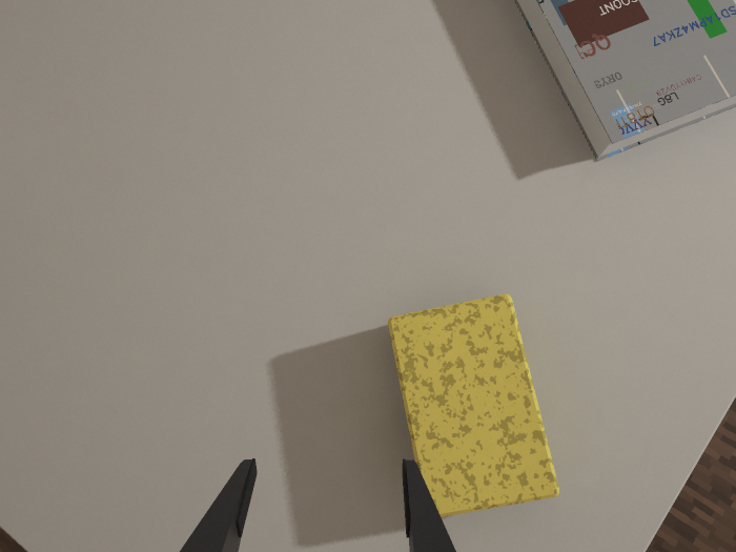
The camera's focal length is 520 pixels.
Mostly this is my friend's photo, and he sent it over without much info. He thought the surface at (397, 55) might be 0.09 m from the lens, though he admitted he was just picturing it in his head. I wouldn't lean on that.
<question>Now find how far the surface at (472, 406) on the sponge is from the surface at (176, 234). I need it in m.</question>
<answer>Close to 0.22 m.</answer>
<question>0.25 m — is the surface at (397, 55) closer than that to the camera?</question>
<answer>nope</answer>
